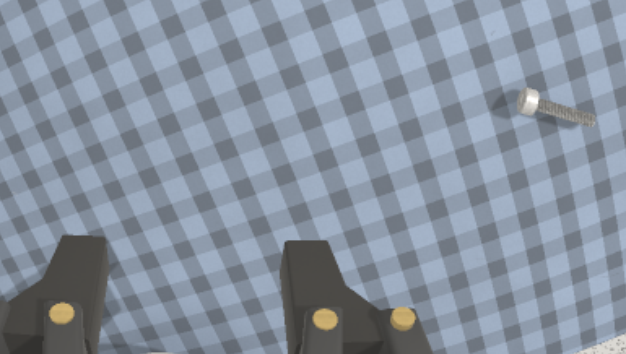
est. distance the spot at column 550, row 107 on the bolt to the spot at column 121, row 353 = 6.7 inches
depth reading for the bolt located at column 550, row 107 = 6.7 inches
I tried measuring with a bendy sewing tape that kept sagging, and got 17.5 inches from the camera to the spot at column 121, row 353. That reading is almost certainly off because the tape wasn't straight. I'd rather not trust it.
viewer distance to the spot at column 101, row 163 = 7.4 inches
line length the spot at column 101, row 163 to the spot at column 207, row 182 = 1.4 inches
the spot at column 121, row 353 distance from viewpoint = 8.4 inches
